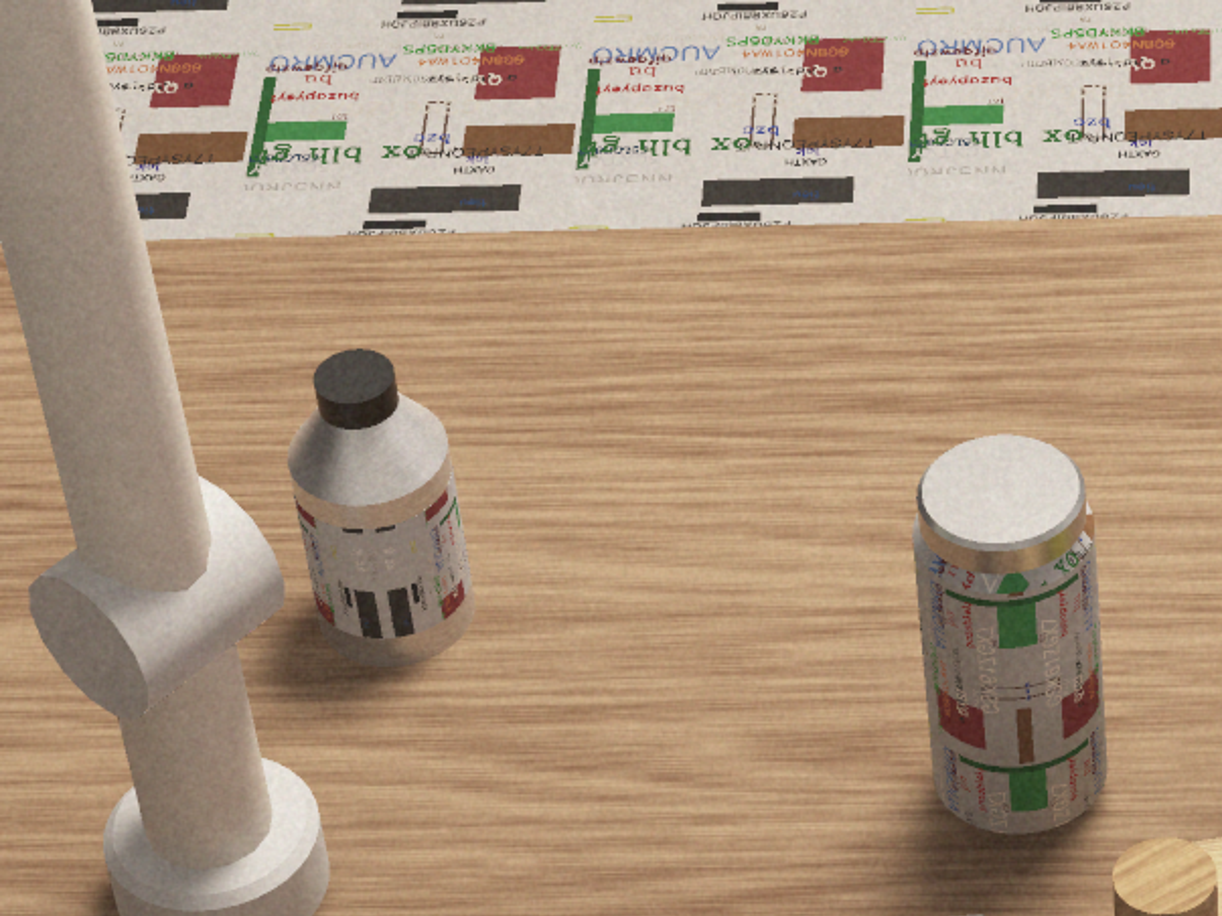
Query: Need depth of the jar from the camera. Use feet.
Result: 6.2 feet.
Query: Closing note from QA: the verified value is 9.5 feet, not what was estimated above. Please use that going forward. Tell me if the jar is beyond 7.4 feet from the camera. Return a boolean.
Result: True
